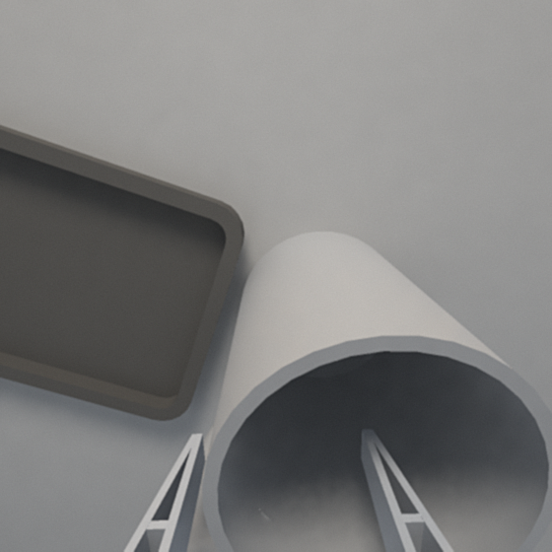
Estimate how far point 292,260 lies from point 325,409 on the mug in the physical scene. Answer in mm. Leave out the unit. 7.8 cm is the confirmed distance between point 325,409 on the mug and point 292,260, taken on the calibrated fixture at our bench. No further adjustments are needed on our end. 78
